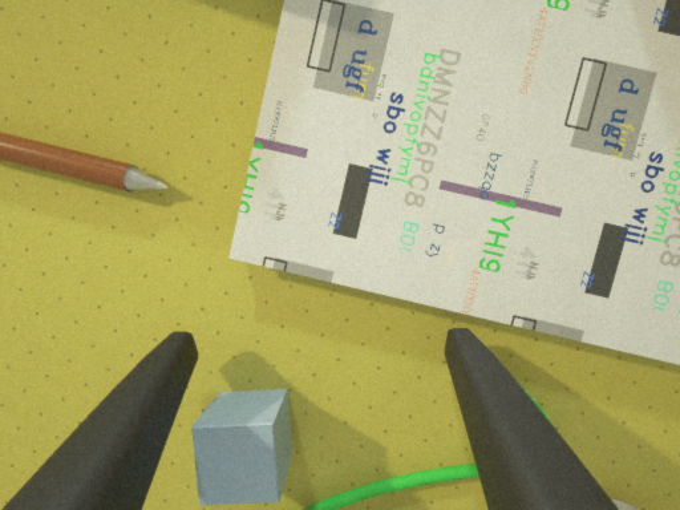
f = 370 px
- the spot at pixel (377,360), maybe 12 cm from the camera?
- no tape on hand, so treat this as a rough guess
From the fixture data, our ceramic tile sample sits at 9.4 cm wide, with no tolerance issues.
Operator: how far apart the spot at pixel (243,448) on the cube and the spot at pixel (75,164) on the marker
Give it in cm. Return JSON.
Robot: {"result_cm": 13.3}
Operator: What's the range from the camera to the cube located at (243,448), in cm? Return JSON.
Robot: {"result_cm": 14}
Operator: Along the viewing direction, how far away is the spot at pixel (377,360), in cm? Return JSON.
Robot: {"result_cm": 16.8}
